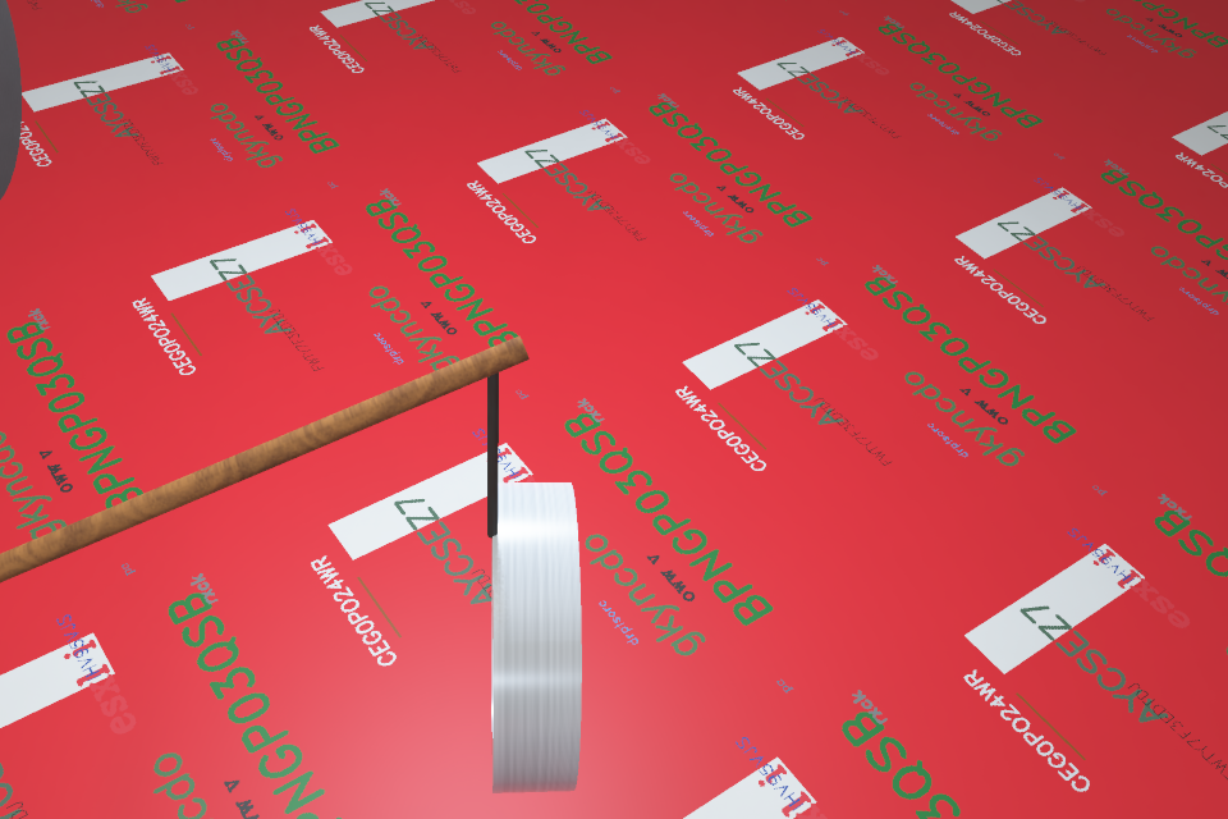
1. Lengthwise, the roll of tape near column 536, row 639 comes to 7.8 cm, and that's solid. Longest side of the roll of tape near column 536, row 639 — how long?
7.8 cm
